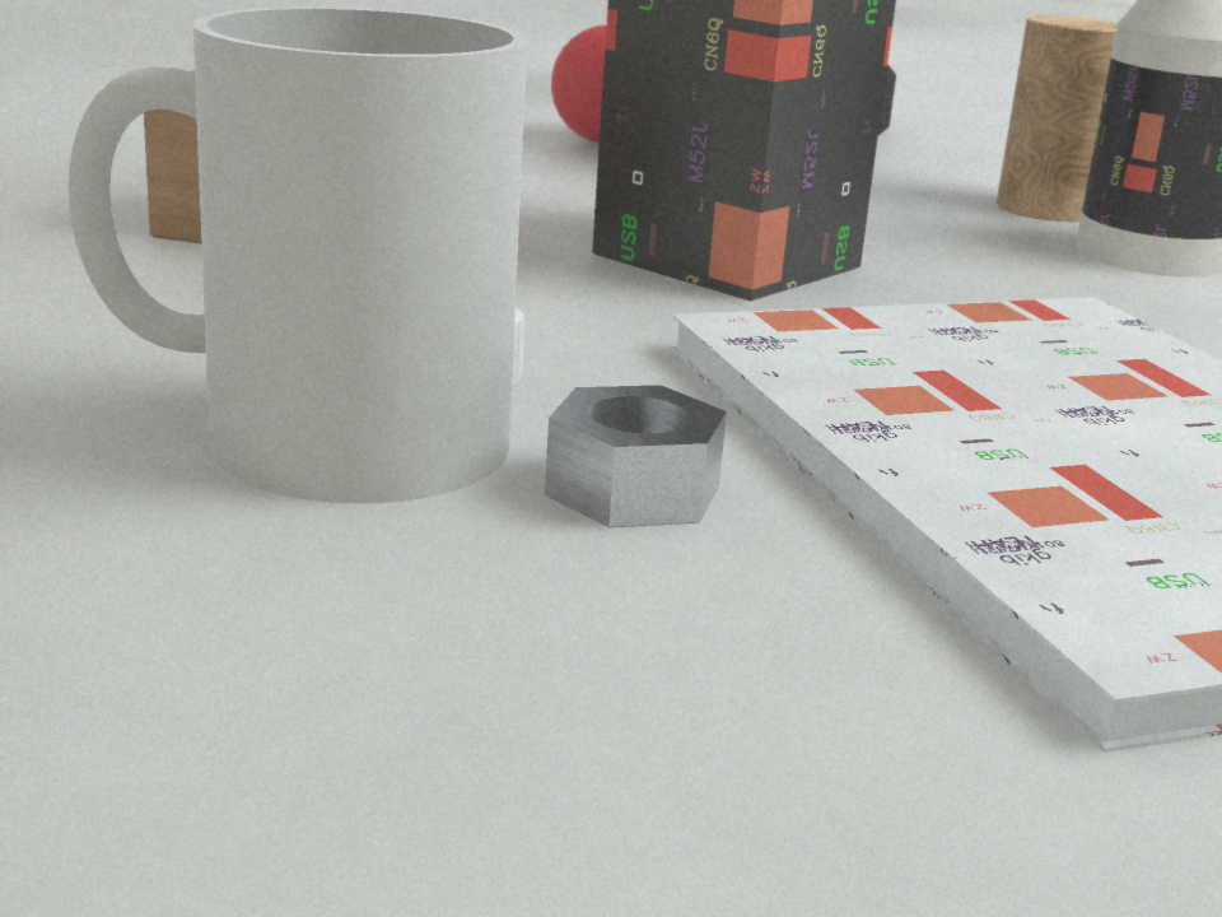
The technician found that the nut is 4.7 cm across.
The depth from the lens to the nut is 40 cm.
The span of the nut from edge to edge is 4.7 cm.
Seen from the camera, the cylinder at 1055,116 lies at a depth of 74.7 cm.
